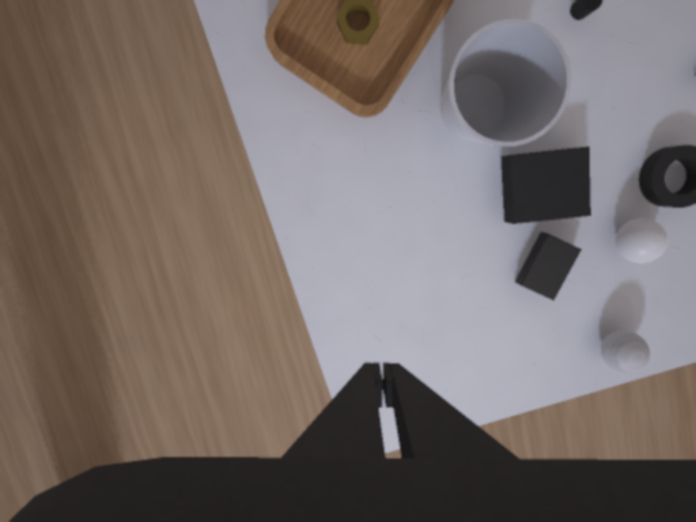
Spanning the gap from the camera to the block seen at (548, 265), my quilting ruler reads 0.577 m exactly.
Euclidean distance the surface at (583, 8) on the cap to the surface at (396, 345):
0.451 m
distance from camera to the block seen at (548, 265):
0.577 m
